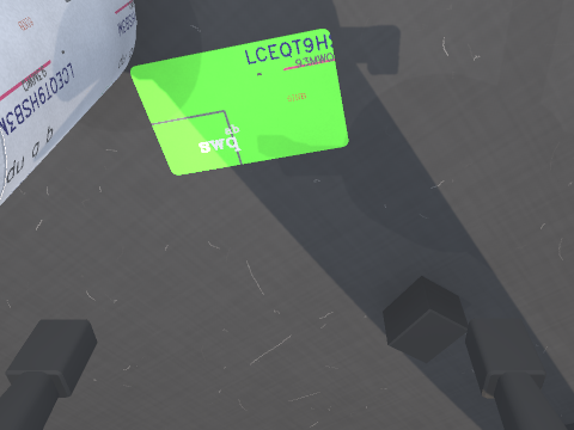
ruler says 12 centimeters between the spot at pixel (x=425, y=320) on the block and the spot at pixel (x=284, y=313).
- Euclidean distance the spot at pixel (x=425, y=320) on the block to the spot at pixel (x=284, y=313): 12 centimeters
